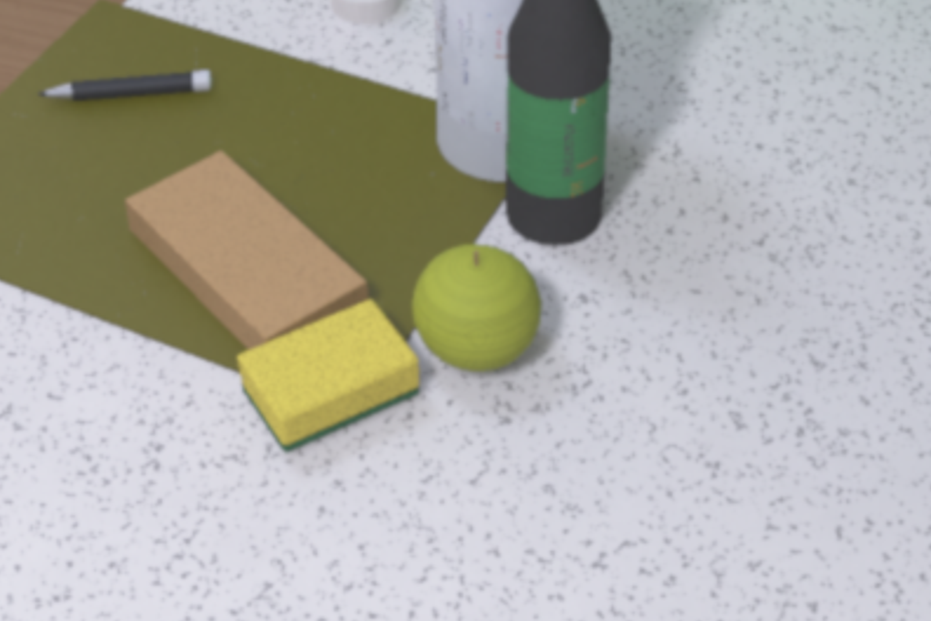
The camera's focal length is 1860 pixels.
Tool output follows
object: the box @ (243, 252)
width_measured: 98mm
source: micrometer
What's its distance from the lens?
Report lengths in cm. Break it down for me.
True span = 9.8 cm (your figure)
Opposite edges: (199, 298), (285, 211)
Span in the image = √((285 - 199)² + (298 - 211)²) = 122 px
Distance = focal length × true span / span in the image = 1860 × 9.8 / 122 = 149.4 cm
